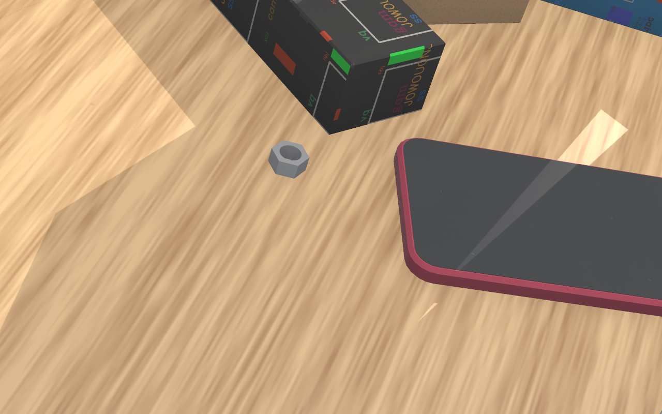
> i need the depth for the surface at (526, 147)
23.8 inches or so.
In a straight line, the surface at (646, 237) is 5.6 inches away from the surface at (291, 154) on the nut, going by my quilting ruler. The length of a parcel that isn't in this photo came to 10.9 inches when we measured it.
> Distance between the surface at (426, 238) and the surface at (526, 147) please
It comes to 3.6 inches.
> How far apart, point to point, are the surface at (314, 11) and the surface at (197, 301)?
I get 5.5 inches.
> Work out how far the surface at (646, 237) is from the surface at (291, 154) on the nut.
According to the information above, 5.6 inches.
